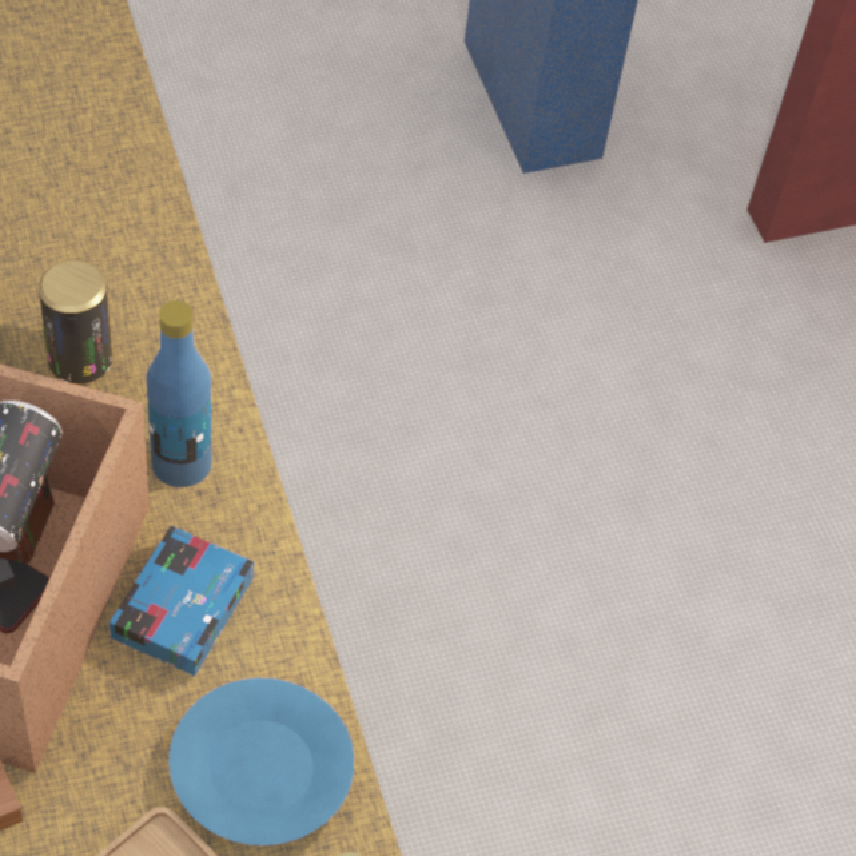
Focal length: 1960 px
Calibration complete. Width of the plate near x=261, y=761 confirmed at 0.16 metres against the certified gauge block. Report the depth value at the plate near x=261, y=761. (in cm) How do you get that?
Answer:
Physical span ≈ 16.0 cm (given)
Opposite edges: (170, 761), (353, 761)
Apparent span = 353 - 170 = 183 px
Distance = focal length * physical span / apparent span = 1960 * 16.0 / 183 = 171.4 cm
